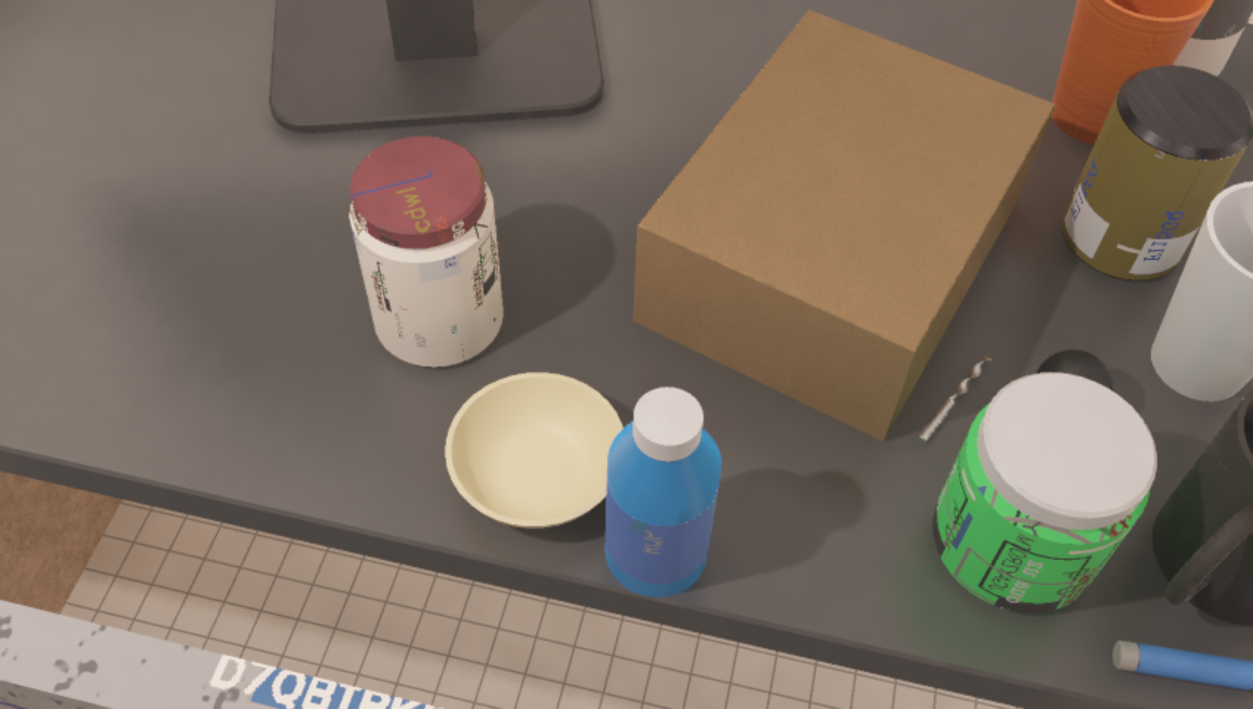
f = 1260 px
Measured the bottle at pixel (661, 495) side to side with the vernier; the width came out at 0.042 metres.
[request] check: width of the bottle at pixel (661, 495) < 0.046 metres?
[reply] yes
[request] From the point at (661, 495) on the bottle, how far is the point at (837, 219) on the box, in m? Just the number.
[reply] 0.167
